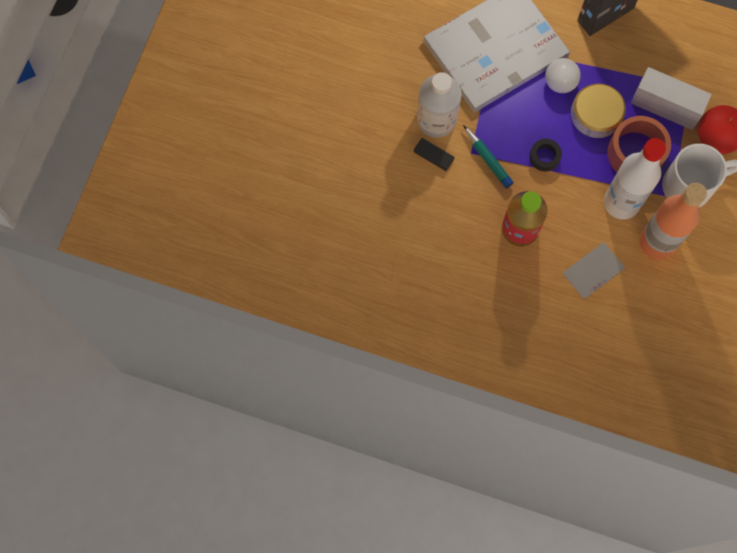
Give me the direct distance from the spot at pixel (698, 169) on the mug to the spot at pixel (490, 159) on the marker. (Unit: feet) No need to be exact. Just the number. 1
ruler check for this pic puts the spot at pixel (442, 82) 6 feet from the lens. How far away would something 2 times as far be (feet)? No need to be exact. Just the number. 12
